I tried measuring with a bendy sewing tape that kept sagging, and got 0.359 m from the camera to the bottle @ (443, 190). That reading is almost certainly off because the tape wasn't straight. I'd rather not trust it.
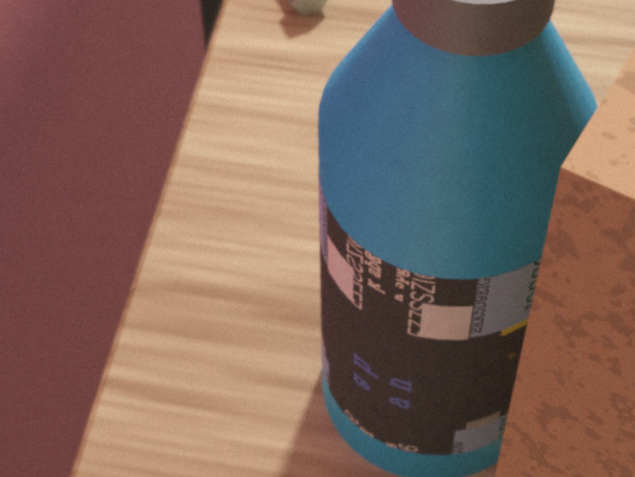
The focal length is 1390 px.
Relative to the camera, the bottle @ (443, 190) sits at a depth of 0.263 m.
